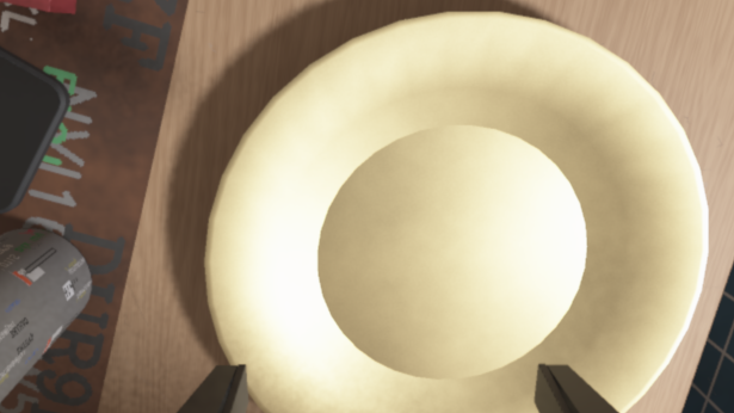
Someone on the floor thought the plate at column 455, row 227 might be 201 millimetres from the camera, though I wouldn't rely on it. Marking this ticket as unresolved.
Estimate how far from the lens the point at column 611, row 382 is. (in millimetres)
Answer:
315 millimetres
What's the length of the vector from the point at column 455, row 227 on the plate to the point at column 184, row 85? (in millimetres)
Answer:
148 millimetres
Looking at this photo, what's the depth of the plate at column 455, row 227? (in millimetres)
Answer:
301 millimetres
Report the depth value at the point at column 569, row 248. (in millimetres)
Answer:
308 millimetres
